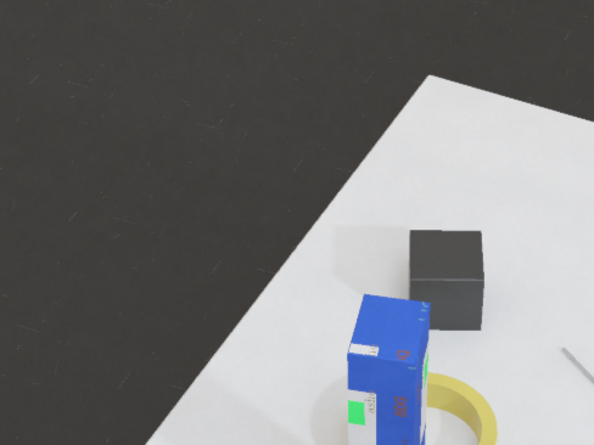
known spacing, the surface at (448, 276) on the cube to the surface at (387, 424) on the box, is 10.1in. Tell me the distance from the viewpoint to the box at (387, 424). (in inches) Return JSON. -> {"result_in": 36.4}
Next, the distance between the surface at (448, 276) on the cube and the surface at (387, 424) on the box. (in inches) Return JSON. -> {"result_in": 10.1}
